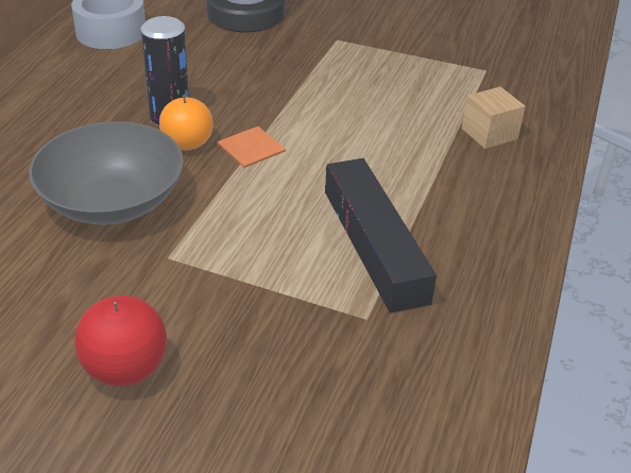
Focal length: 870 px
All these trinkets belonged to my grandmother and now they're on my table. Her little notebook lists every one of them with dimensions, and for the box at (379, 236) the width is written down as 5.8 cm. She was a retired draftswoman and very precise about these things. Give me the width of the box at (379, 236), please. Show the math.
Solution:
Actual size = 5.8 cm (your figure)
Answer: 5.8 cm
